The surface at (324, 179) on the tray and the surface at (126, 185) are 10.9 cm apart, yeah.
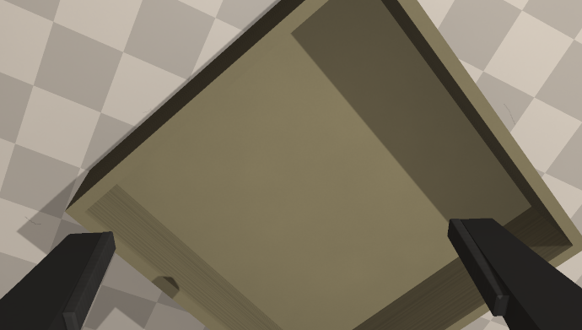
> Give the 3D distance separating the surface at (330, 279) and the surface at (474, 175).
approximately 10.6 cm
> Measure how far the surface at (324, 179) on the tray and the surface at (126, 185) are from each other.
10.9 cm
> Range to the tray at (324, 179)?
approximately 29 cm
